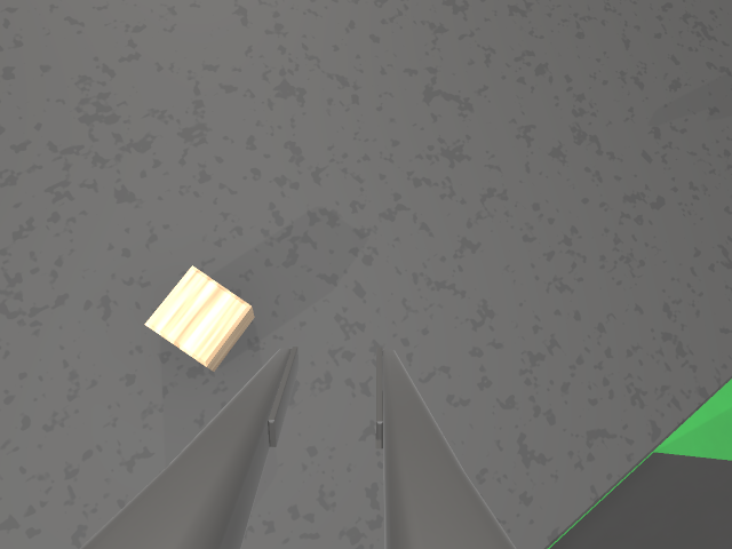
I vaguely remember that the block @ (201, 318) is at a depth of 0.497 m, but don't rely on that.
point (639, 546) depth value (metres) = 0.786
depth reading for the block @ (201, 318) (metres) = 0.205
